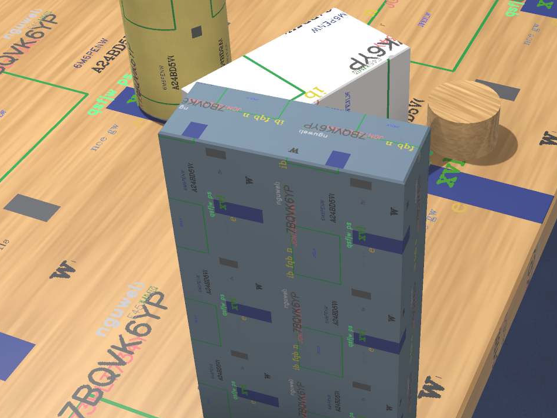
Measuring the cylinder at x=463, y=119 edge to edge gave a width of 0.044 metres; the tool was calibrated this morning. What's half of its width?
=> 0.022 metres
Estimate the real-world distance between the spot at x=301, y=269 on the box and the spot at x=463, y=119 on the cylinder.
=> Around 0.263 metres
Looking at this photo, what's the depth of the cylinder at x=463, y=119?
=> Around 0.673 metres
